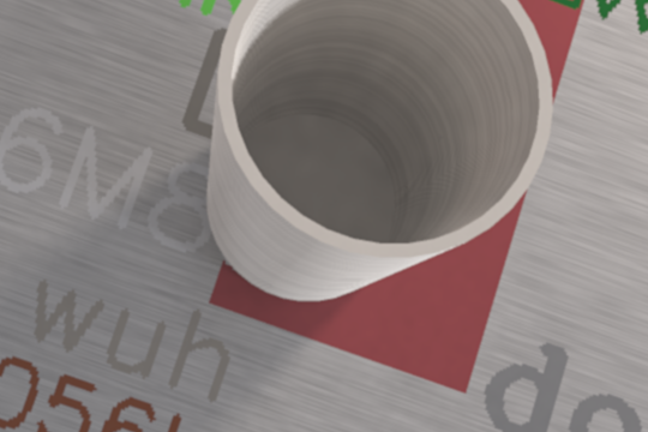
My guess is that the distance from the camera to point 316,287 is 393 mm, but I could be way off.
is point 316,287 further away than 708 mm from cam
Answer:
no
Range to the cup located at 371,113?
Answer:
The camera sees the cup located at 371,113 at a depth of 574 mm.
